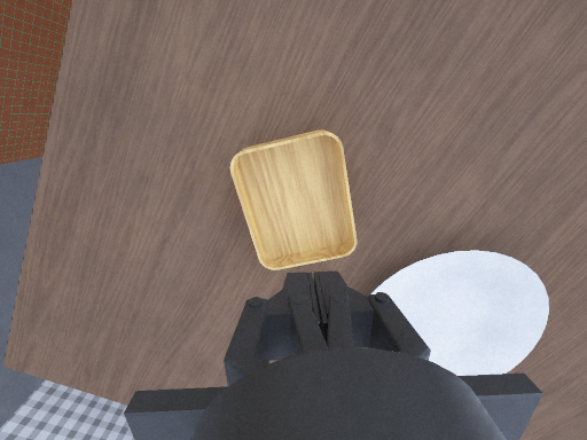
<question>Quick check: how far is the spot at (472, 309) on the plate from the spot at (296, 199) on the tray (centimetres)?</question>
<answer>About 20 centimetres</answer>
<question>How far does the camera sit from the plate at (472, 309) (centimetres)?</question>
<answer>About 24.6 centimetres</answer>
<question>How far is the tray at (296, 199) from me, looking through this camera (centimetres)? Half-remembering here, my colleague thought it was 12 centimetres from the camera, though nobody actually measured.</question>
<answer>About 20.3 centimetres</answer>
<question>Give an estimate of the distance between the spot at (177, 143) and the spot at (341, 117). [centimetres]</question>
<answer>About 12 centimetres</answer>
